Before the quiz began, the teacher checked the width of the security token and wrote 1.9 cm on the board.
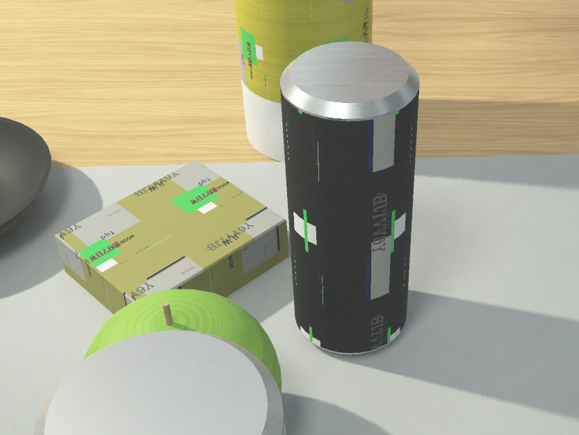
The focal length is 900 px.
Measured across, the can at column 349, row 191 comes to 5.1 cm.
